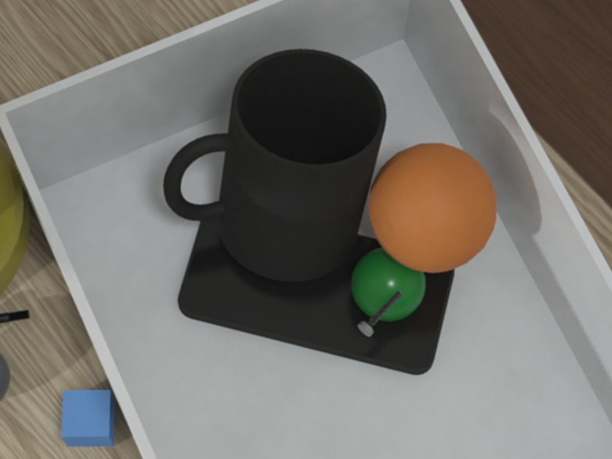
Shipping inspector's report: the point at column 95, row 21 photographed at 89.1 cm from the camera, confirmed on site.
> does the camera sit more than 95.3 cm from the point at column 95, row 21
No
